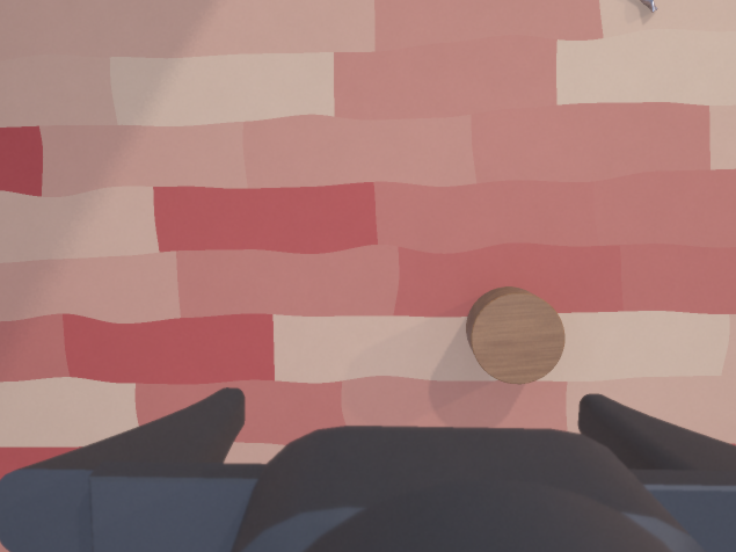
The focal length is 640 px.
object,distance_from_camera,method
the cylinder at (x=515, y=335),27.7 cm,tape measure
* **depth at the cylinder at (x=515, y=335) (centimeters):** 27.7
